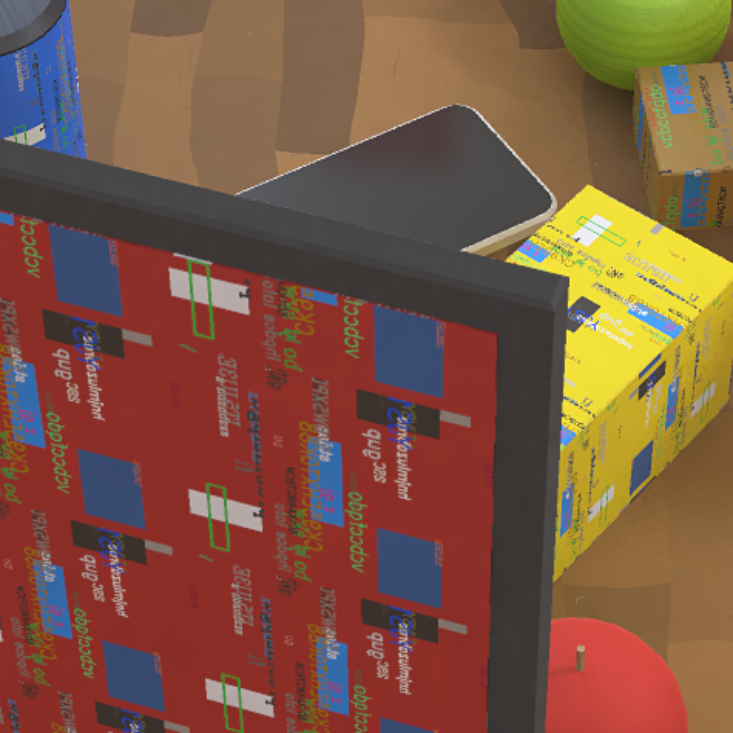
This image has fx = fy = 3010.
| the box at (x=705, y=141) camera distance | 1.136 meters |
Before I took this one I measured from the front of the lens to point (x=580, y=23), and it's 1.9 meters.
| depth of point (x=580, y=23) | 1.9 meters |
